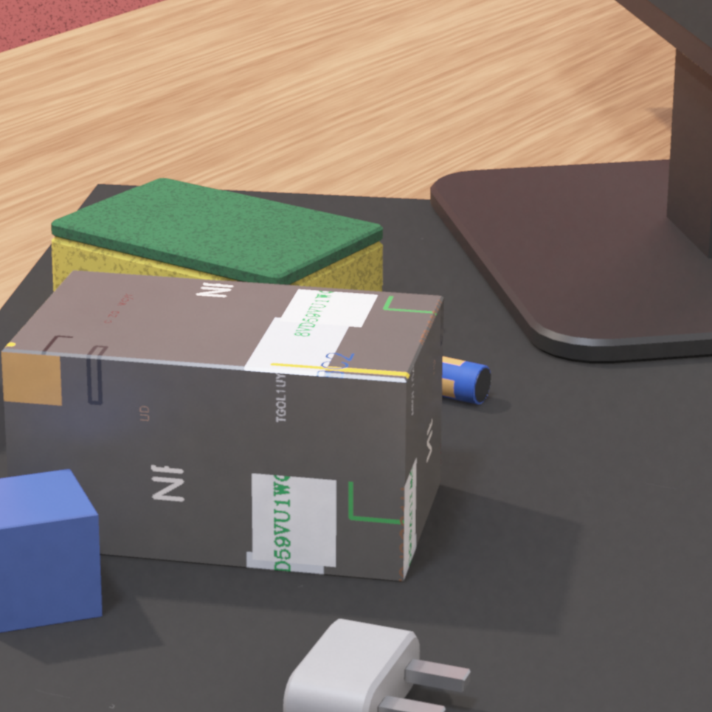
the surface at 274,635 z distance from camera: 28.2 inches.
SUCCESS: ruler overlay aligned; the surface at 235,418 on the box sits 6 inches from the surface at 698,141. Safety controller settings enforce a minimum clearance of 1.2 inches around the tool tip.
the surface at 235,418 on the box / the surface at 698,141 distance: 6 inches.
